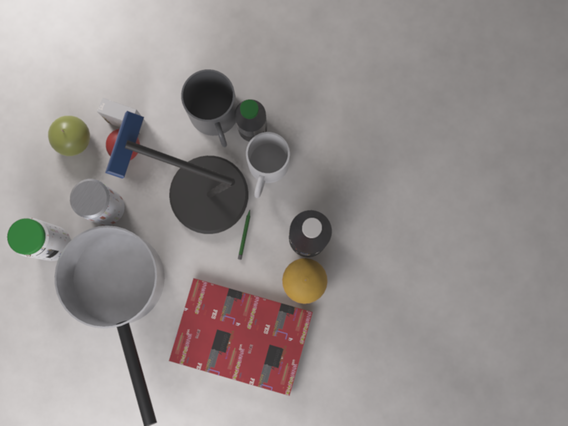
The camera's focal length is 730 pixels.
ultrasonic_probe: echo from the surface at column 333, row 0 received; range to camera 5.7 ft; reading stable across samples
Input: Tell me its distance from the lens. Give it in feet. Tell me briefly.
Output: In camera coordinates, the surface at column 333, row 0 has a depth of 5.7 ft.
